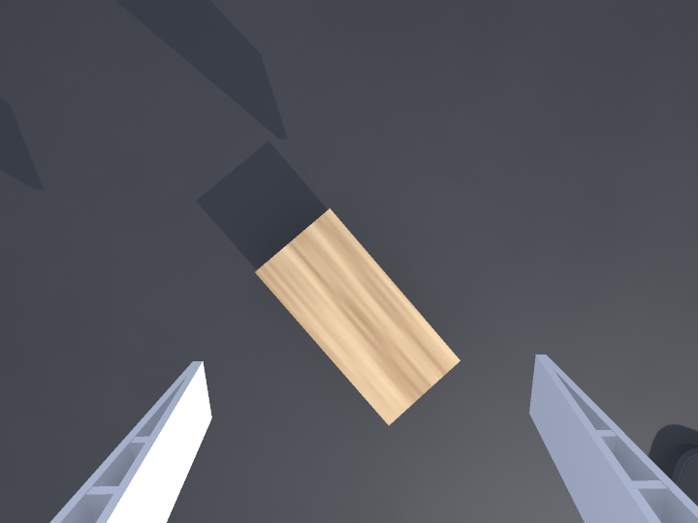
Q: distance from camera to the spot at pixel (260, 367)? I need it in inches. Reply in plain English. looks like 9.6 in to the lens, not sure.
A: Roughly 7.1 in from the viewpoint.
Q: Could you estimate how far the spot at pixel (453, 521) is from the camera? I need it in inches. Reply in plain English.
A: It's about 7.3 in away.
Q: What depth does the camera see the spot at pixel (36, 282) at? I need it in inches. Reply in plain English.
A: 6.9 in from the camera.
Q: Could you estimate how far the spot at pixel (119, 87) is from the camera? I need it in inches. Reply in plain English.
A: Roughly 7 in from the viewpoint.
